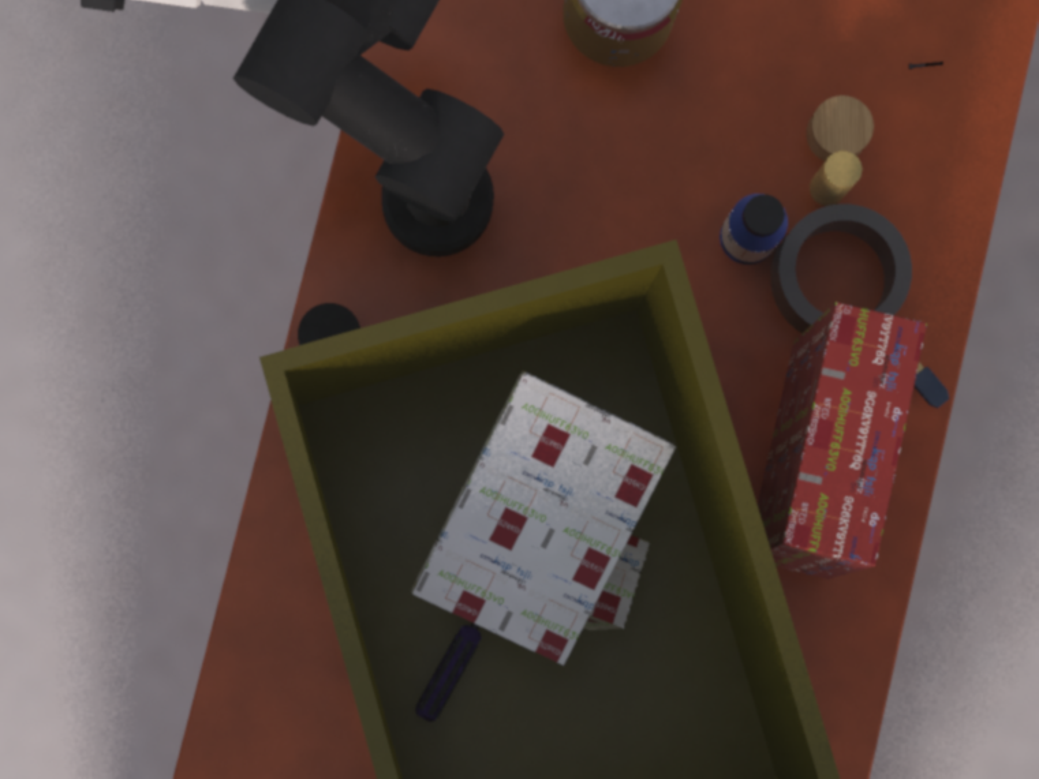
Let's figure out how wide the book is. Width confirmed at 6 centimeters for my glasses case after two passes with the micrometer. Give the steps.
Depth ≈ 185.1 cm
Edge pixels: (467, 481), (617, 556)
Span in the image = √((617 − 467)² + (556 − 481)²) = 168 px
Focal length ≈ 2580 px
Real span = depth × span in the image ÷ focal length = 185.1 × 168 ÷ 2580 = 12.1 cm
